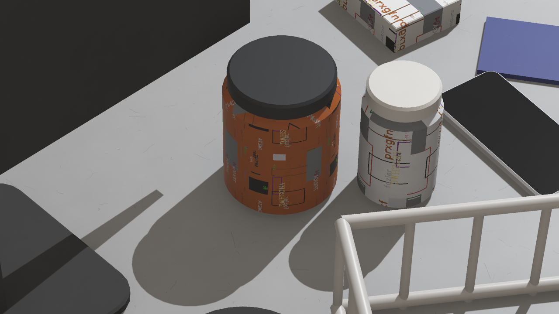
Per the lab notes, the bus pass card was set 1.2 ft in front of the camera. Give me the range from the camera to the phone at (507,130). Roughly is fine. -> About 4 ft
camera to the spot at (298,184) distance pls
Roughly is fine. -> About 4 ft
